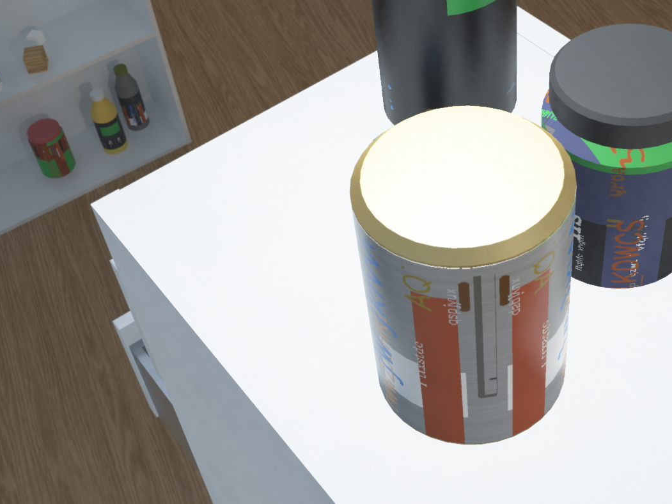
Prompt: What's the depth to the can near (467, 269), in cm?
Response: 33.4 cm

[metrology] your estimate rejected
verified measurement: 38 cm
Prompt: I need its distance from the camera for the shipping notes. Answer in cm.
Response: 38 cm

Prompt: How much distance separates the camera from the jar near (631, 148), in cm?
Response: 44.6 cm

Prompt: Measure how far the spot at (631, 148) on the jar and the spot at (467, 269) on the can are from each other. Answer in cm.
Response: 11.2 cm

